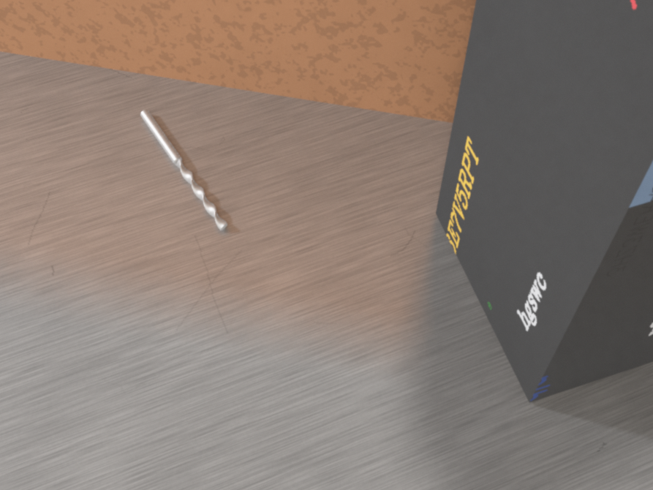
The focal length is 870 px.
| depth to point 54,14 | 285 millimetres |
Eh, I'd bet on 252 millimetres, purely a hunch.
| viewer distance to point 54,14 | 285 millimetres |
